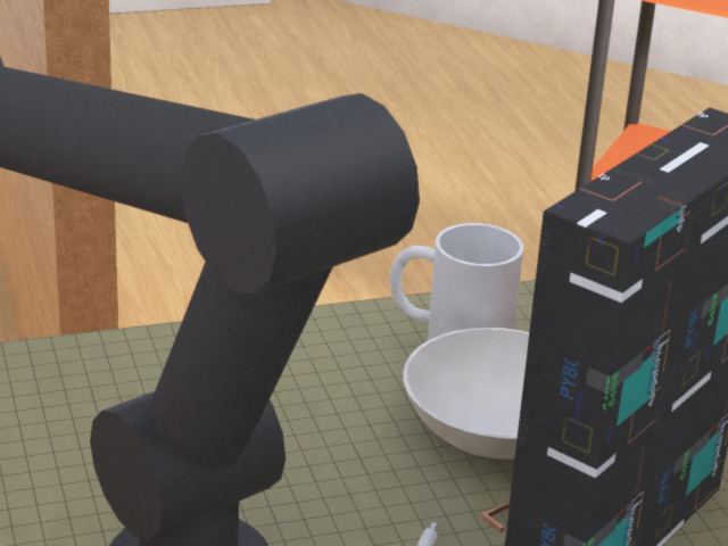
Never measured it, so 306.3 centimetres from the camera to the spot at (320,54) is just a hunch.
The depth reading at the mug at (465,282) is 129.4 centimetres.
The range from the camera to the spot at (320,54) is 388.6 centimetres.
